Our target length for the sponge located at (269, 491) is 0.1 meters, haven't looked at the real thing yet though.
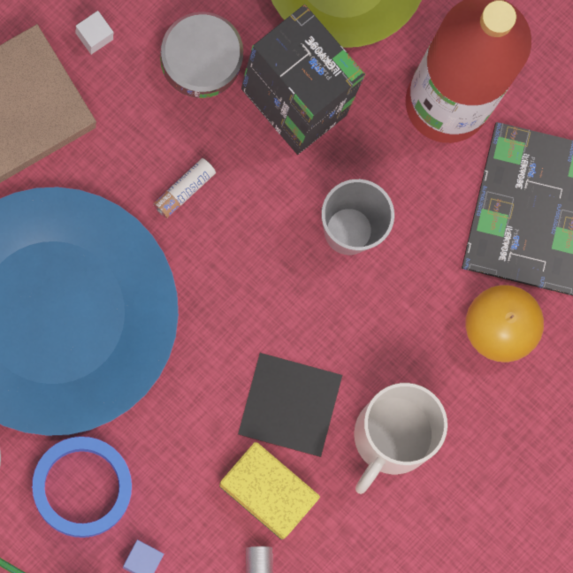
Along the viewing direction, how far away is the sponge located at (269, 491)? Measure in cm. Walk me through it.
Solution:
Real size ≈ 8.4 cm
Endpoints: (237, 463), (301, 518)
Size in pixels = sqrt((301 - 237)^2 + (518 - 463)^2) = 84 px
Focal length ≈ 2460 px
Distance = focal length * real size / size in pixels = 2460 * 8.4 / 84 = 246.0 cm
